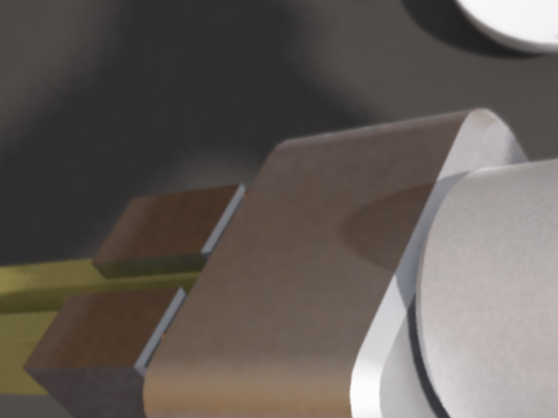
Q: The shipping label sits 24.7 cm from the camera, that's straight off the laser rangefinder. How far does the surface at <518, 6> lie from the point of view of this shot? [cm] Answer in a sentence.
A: The depth is 61.1 centimetres.
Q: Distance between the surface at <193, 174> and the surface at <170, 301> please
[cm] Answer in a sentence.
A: It's about 35.3 centimetres.
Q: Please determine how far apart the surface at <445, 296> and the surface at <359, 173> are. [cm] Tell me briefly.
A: Looks like 3.9 centimetres.
